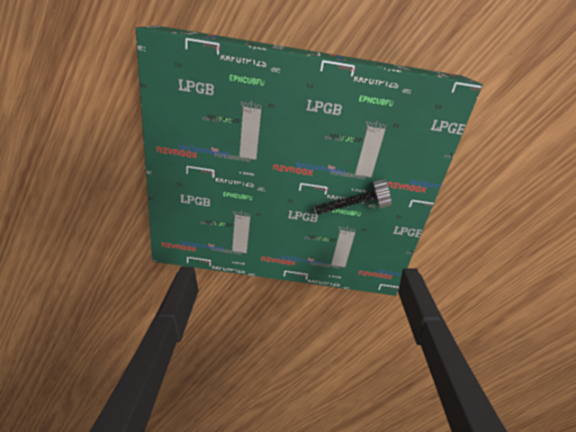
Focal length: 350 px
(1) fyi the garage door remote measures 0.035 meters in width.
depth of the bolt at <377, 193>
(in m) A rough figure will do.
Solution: 0.16 meters
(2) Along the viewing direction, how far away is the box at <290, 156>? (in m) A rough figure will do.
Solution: 0.17 meters
